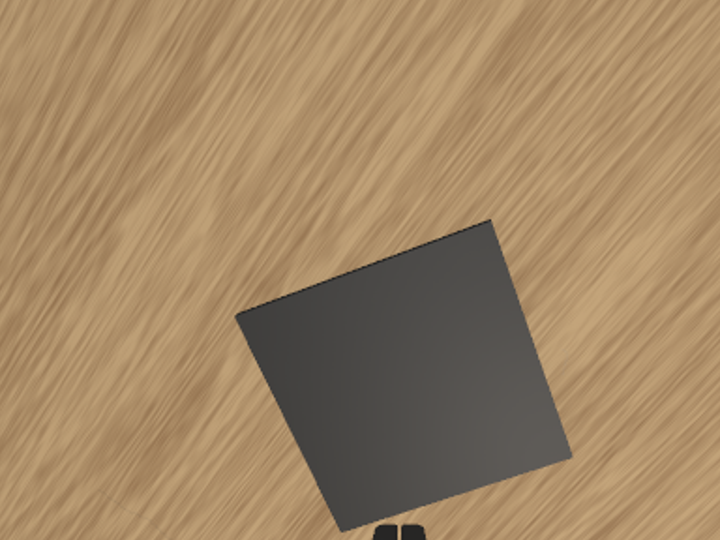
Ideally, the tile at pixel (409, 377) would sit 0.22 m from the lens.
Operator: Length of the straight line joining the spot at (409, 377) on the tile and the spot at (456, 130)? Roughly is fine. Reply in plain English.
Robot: Just about 0.08 m.
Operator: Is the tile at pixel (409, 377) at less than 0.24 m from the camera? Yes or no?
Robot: yes
